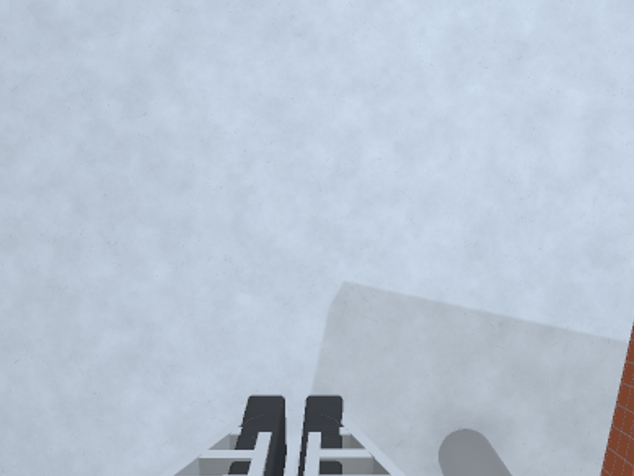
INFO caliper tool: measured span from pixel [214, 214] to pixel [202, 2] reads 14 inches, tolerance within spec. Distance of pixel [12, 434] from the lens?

45.3 inches.

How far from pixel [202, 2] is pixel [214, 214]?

14 inches.

